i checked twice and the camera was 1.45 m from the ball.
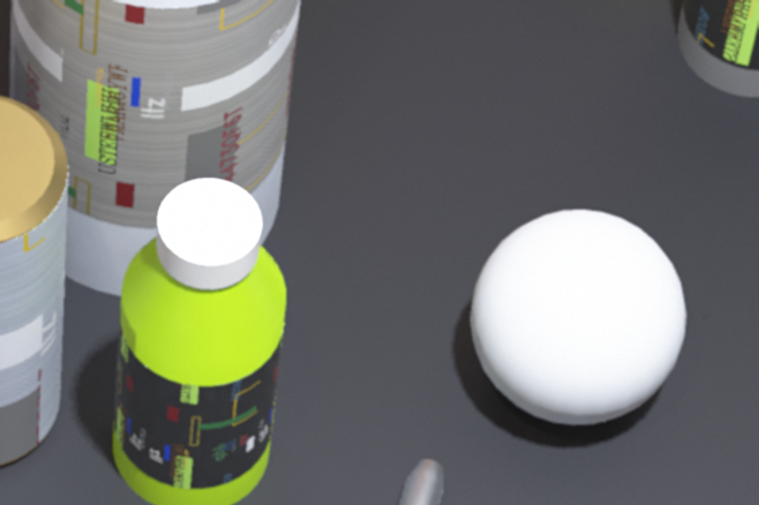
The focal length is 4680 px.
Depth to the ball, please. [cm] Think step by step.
Depth ≈ 145.0 cm (as stated)
Answer: 145.0 cm
